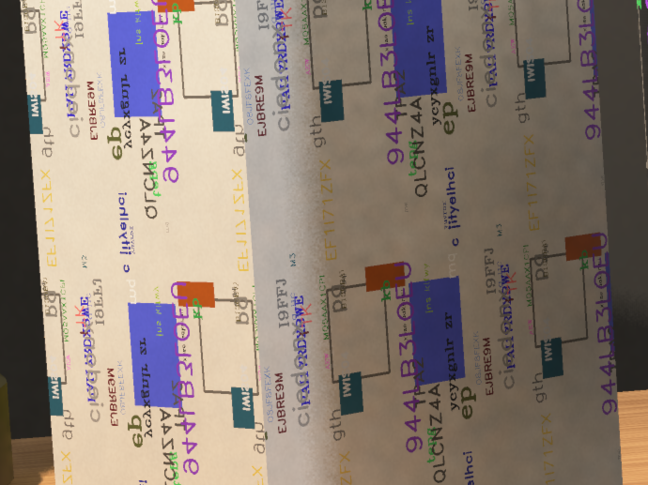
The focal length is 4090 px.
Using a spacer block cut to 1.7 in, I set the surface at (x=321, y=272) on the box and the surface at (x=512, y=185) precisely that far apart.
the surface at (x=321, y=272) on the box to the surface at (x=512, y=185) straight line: 1.7 in
